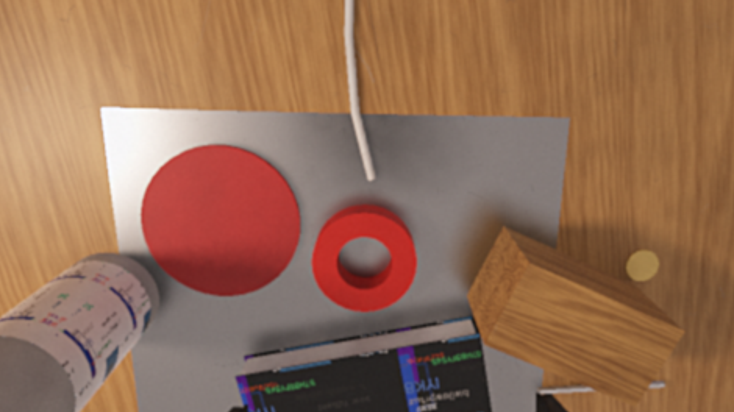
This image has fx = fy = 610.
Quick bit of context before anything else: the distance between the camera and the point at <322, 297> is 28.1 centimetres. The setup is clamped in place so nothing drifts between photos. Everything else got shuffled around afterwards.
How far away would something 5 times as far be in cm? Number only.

140.5

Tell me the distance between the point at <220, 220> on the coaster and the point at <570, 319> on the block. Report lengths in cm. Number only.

15.3

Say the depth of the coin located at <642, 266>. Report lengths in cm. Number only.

27.3

